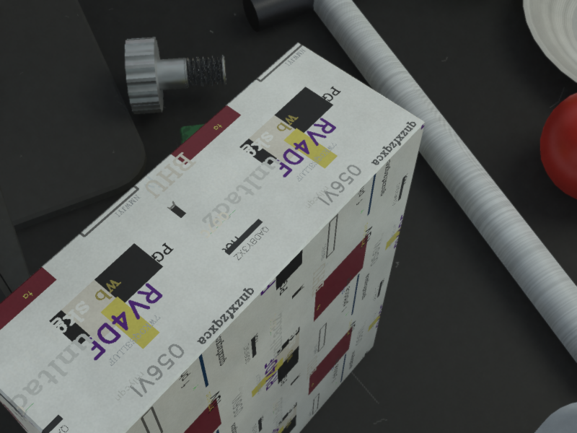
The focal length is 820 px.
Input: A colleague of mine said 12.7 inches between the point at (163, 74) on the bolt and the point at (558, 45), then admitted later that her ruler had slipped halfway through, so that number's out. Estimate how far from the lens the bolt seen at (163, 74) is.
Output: 20.6 inches
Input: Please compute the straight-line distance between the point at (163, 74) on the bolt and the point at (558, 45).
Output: 10.6 inches
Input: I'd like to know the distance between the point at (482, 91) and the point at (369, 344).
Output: 8.2 inches
